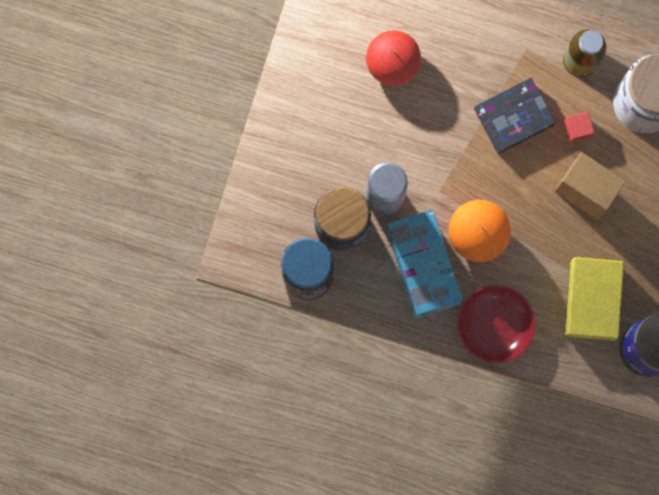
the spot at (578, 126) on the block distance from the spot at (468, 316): 0.3 m
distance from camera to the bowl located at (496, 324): 2.7 m
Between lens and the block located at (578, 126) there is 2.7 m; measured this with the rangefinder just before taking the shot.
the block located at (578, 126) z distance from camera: 2.7 m
